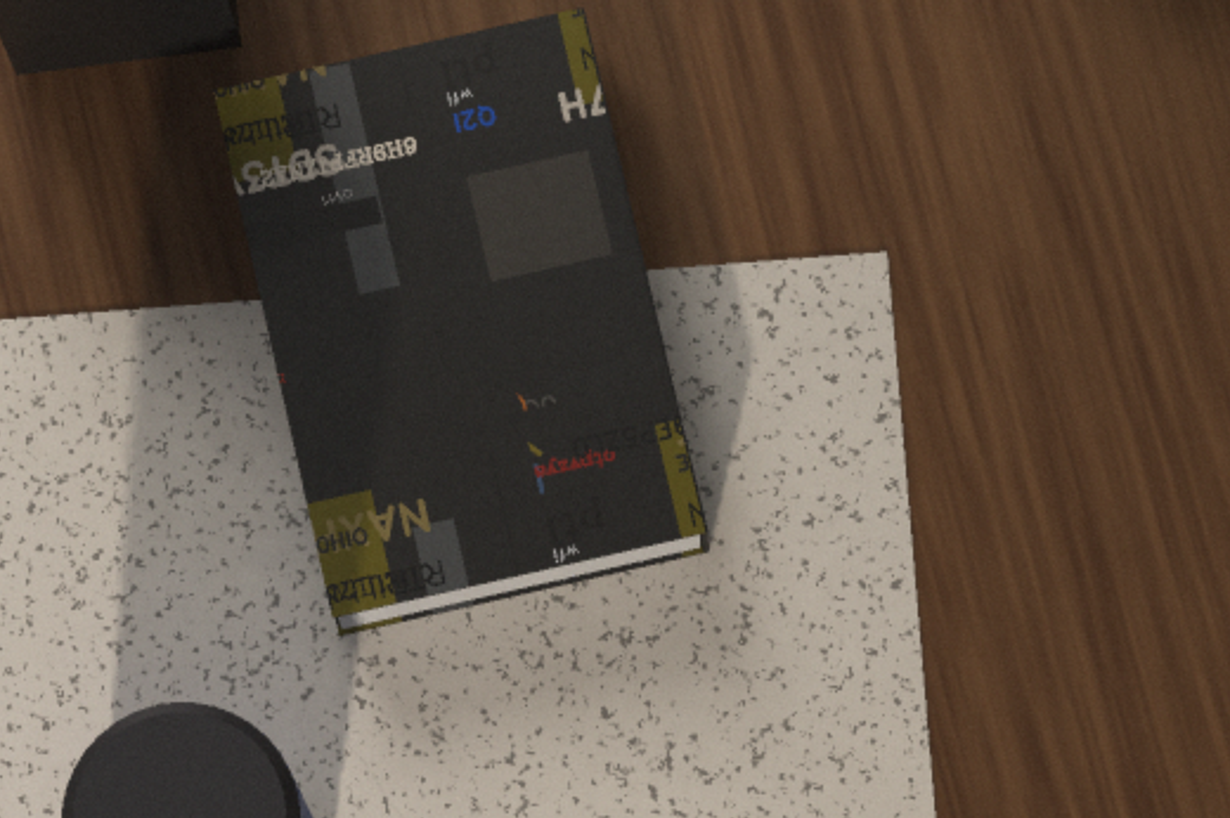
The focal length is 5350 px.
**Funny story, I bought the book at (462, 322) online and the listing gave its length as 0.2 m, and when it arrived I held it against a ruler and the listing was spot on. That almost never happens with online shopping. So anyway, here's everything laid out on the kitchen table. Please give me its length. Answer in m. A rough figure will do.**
0.2 m

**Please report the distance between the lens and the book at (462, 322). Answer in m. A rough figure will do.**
about 1.9 m

